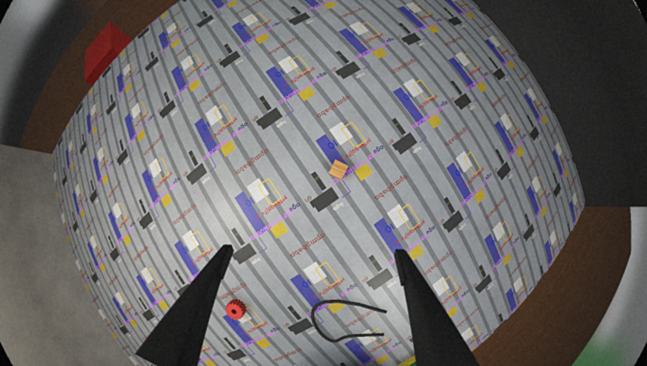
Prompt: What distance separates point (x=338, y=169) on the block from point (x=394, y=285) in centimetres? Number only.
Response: 21.7

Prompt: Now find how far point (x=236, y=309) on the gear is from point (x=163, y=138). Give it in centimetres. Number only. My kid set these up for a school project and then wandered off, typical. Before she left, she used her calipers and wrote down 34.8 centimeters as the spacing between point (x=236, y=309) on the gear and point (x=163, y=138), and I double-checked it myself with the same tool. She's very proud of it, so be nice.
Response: 34.8

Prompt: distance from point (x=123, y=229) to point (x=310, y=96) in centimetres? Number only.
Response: 48.7

